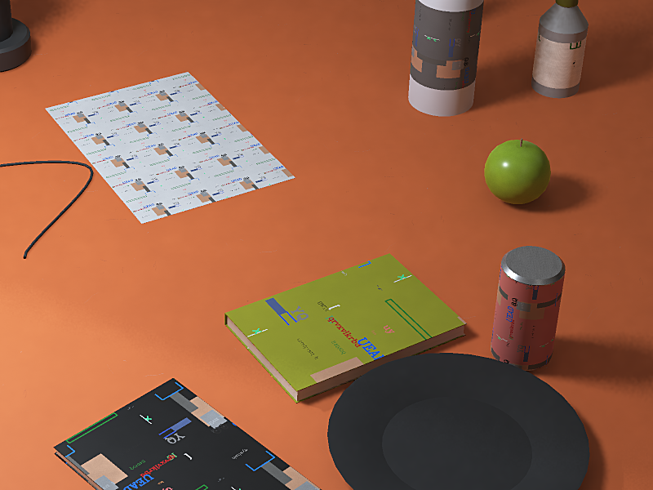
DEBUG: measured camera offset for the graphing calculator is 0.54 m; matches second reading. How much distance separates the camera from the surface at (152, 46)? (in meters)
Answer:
around 2.17 m
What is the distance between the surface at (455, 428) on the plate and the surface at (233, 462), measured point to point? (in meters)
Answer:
around 0.23 m
